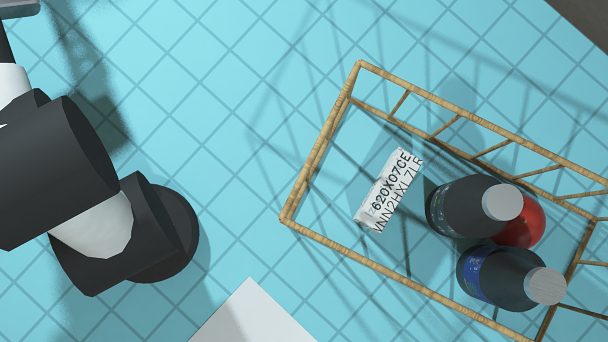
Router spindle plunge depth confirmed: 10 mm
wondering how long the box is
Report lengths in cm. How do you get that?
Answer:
Distance ≈ 79.1 cm
Endpoints: (365, 227), (409, 153)
Apparent span = √((409 − 365)² + (227 − 153)²) = 86 px
Focal length ≈ 780 px
True span = distance × apparent span / focal length = 79.1 × 86 / 780 = 8.7 cm
